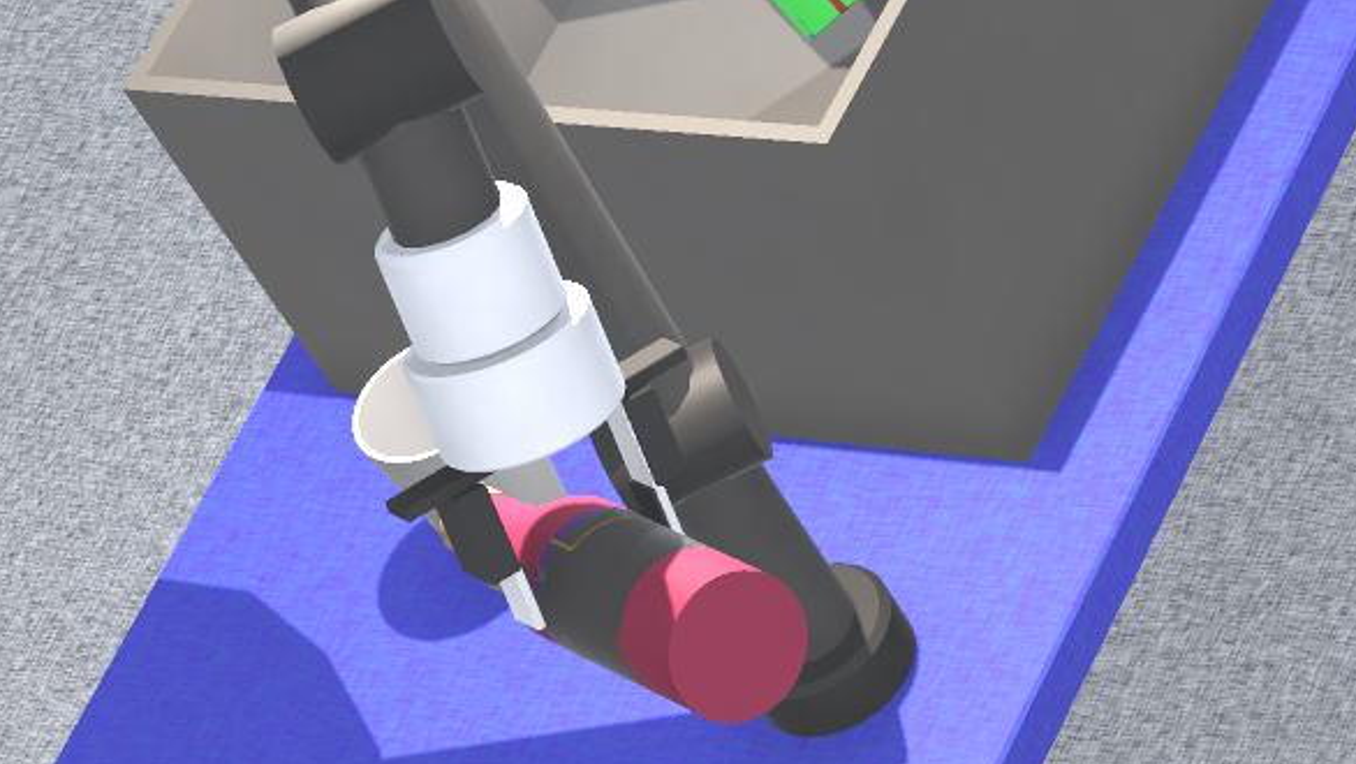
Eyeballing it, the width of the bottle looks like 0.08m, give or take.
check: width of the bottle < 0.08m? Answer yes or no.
Yes

